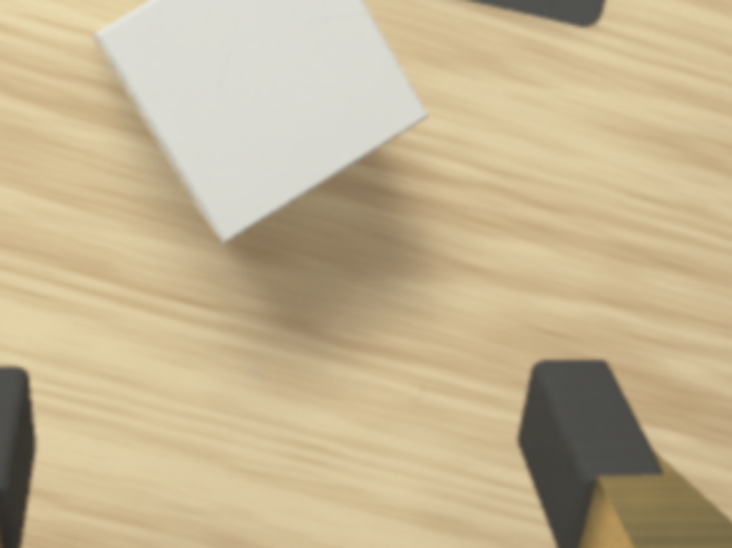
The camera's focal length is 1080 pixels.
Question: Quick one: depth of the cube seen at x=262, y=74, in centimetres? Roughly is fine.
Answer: 15 centimeters

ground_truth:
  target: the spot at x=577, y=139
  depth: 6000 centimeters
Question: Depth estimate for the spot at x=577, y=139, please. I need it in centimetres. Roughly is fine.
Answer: That 6000 centimeters doesn't fit this picture. I'd estimate 21 centimeters.

